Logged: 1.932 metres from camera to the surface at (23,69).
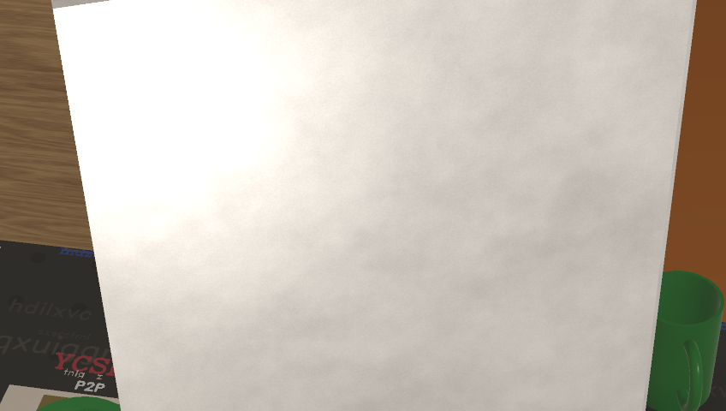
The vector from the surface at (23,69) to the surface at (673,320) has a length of 1.086 metres.
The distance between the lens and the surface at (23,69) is 1.932 metres.
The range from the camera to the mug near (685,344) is 0.996 metres.
